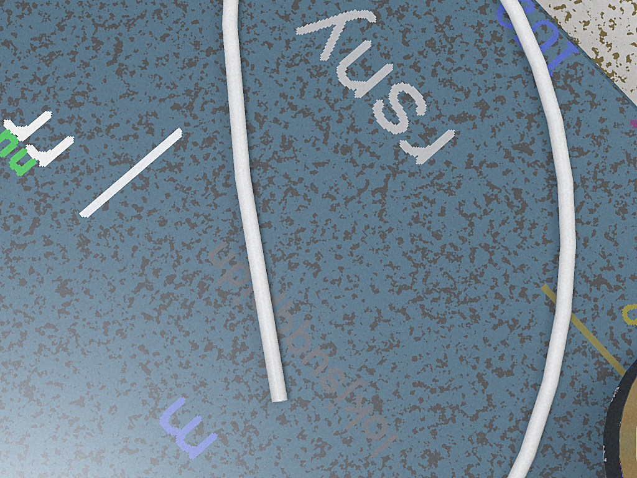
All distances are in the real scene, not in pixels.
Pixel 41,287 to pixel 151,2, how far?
4in
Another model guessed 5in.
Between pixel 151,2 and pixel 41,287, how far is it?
4in
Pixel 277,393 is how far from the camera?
19in
